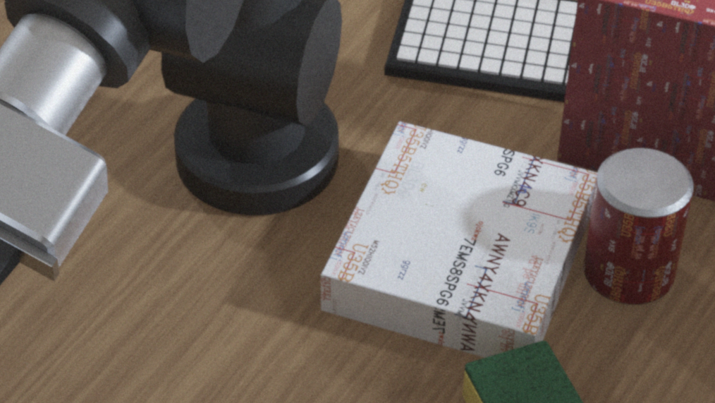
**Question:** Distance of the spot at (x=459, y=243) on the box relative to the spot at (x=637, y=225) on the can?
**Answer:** My estimate is 0.5 feet.

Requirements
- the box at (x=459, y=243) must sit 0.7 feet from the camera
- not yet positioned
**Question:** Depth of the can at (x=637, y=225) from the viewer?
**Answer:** It's roughly 4.6 feet from the lens.

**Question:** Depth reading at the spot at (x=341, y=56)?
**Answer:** It's roughly 5.5 feet from the lens.

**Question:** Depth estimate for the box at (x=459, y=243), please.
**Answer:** About 4.8 feet from the camera.

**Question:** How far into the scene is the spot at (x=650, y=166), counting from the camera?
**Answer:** It's about 4.7 feet away.

